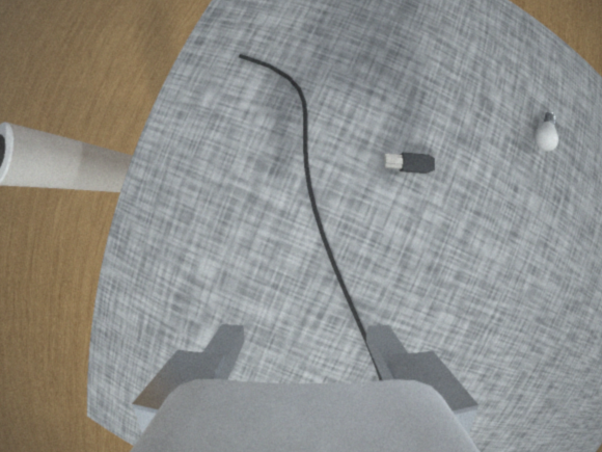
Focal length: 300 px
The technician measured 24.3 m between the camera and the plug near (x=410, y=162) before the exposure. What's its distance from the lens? I think there's been a mix-up: it looks like 24.3 cm, not 24.3 m.
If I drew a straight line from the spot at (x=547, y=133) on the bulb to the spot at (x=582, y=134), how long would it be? roughly 10.3 cm
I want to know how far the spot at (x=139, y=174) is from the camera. roughly 26.8 cm
